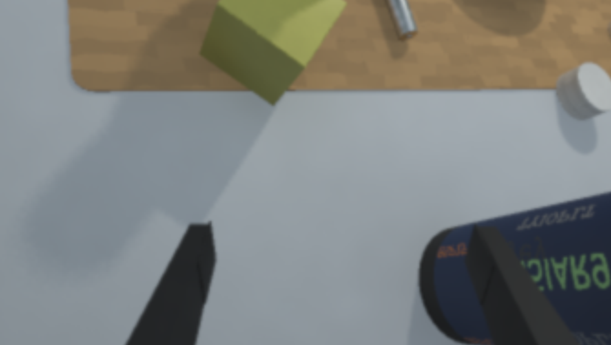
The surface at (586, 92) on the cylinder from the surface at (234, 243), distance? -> 291mm.
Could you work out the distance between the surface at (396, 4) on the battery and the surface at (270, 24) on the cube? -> 125mm.
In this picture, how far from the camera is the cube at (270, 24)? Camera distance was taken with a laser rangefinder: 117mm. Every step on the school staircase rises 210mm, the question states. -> 117mm.
